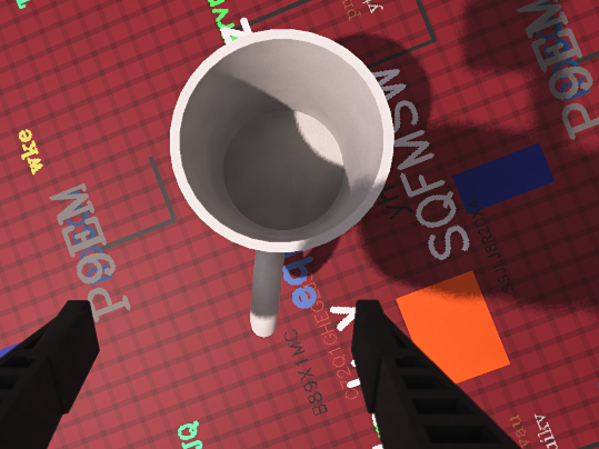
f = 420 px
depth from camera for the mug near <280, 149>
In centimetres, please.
21.3 centimetres.
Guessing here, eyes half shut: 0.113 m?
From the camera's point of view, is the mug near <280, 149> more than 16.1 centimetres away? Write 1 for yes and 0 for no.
1
